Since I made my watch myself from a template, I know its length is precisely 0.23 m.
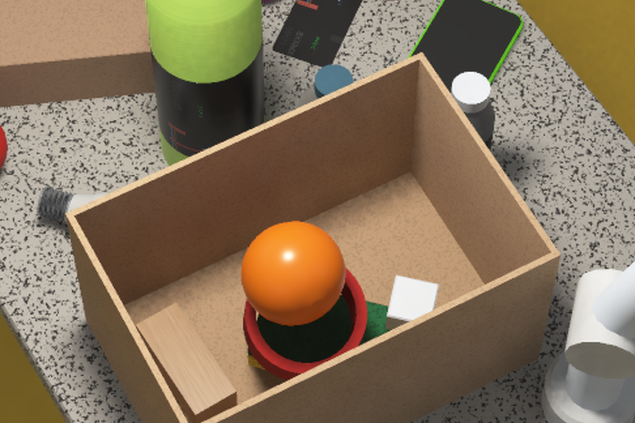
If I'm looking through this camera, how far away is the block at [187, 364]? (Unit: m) Approx. 1.64 m.
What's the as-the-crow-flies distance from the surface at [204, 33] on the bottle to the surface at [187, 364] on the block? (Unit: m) Approx. 0.26 m.
